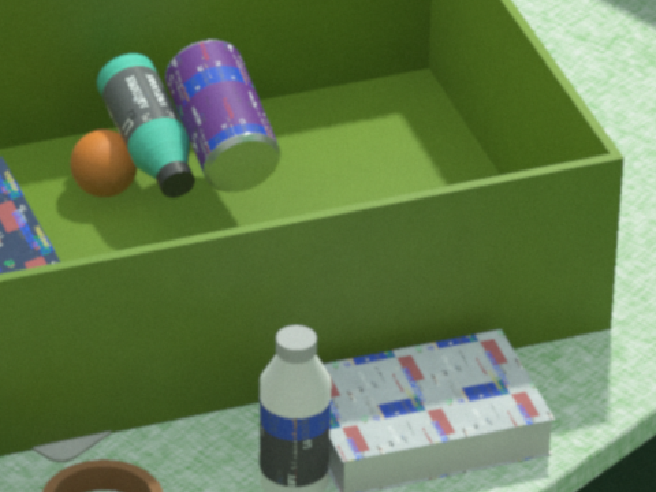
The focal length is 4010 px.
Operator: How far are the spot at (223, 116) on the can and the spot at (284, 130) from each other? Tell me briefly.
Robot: About 0.18 metres apart.
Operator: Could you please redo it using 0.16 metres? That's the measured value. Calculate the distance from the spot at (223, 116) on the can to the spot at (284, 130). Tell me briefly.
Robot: From what you told me, 0.16 metres.
